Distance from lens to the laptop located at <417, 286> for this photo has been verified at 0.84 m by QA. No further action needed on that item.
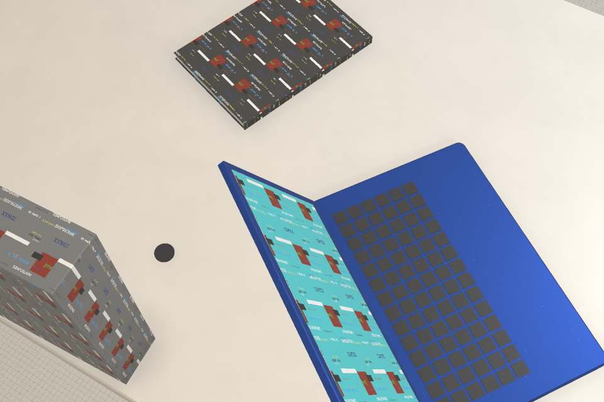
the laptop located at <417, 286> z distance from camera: 0.84 m.
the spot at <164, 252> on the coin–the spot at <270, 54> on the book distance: 0.32 m.
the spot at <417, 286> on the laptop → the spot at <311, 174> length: 0.2 m.
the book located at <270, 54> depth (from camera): 1 m.
